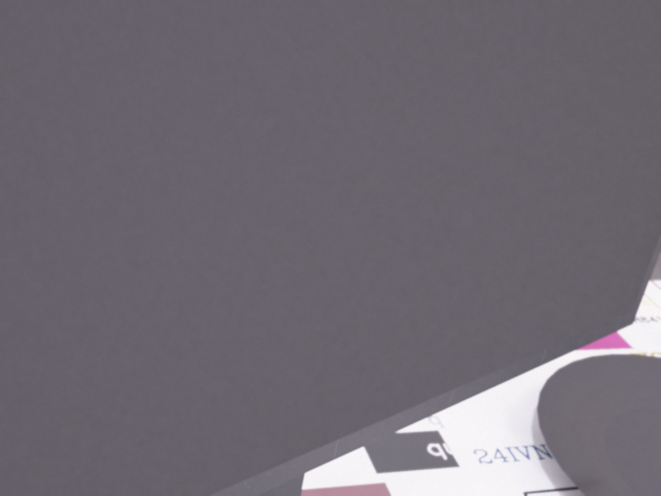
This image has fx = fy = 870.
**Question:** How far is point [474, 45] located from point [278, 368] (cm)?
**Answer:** 12.3

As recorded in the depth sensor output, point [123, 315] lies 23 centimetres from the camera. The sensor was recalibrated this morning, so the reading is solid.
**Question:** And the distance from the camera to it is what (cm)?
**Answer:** 23

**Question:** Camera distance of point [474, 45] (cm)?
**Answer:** 27.6

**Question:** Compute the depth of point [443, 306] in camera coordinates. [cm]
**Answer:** 33.3

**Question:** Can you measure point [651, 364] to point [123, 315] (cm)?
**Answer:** 56.4

